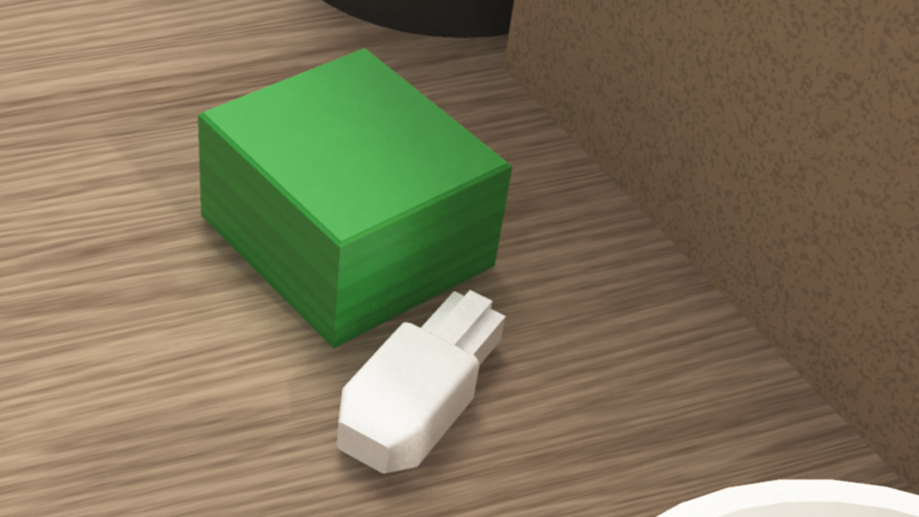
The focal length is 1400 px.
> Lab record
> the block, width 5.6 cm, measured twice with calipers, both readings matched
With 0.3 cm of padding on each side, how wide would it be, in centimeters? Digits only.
6.2
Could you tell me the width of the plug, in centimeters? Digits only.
1.9
